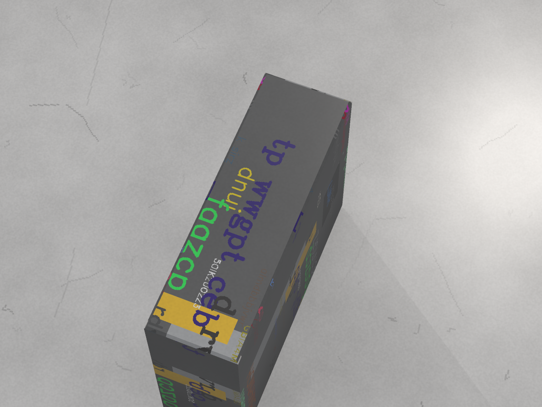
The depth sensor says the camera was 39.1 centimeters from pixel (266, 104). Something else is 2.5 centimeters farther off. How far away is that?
41.6 centimeters.
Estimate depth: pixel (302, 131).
38.7 centimeters.
